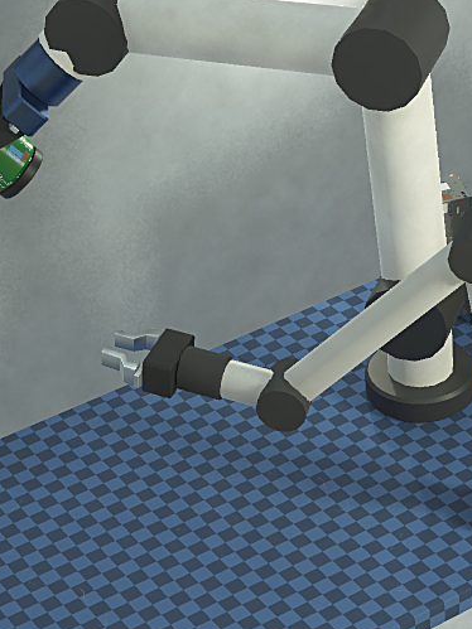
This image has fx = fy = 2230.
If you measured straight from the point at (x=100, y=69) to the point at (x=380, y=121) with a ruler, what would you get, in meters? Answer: The vector from the point at (x=100, y=69) to the point at (x=380, y=121) has a length of 0.37m.
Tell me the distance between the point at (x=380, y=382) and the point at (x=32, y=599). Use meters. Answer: The direct distance between the point at (x=380, y=382) and the point at (x=32, y=599) works out to 0.5m.
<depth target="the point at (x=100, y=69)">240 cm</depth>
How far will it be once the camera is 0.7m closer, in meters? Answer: Going by the figure you gave, it's 1.7m.
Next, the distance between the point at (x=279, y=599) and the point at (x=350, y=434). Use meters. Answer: The Euclidean distance from the point at (x=279, y=599) to the point at (x=350, y=434) measures 0.27m.
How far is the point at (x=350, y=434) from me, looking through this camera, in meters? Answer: In camera coordinates, the point at (x=350, y=434) has a depth of 2.42m.
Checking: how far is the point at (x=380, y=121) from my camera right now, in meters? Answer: In camera coordinates, the point at (x=380, y=121) has a depth of 2.25m.
